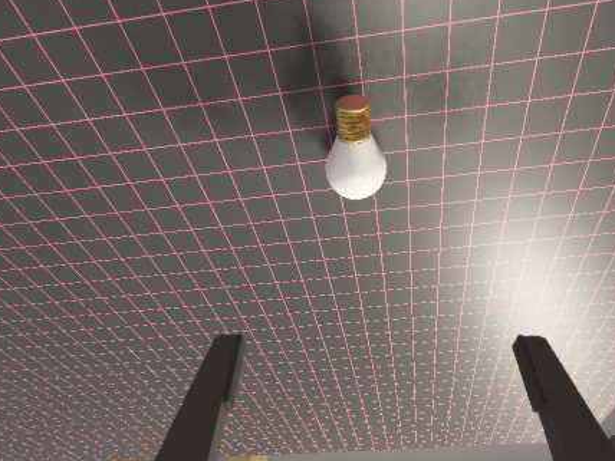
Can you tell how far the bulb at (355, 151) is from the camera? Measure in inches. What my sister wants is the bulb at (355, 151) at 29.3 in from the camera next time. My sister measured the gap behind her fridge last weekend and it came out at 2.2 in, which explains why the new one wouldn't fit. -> 6.4
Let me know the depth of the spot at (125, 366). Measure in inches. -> 13.7
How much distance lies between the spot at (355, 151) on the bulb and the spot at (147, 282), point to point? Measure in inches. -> 6.8
